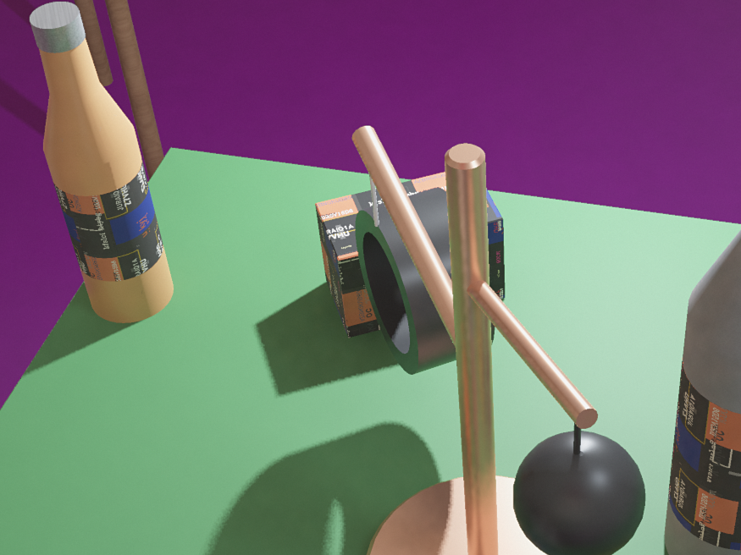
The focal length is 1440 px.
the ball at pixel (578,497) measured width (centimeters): 5.5
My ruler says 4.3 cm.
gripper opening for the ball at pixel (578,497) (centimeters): 4.3
